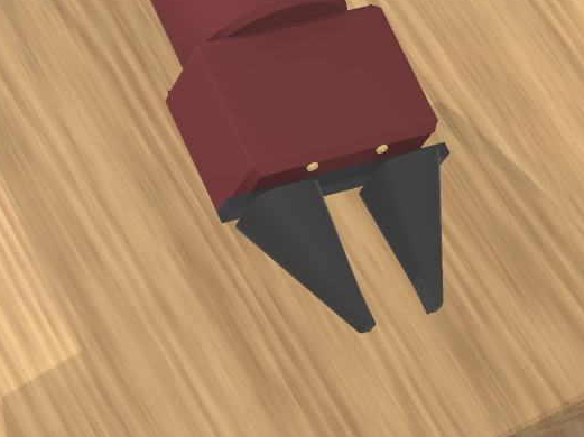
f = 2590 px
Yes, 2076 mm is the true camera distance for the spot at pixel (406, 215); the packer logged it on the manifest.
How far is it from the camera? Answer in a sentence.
The distance between the lens and the spot at pixel (406, 215) is 2076 mm.
